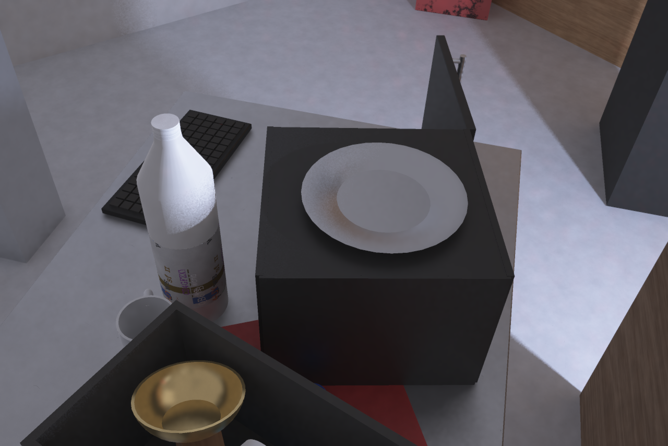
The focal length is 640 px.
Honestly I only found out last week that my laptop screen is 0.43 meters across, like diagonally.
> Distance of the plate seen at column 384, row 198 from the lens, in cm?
76.1
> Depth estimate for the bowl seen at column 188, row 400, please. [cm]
66.5
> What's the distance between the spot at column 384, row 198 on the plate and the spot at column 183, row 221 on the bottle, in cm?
23.8
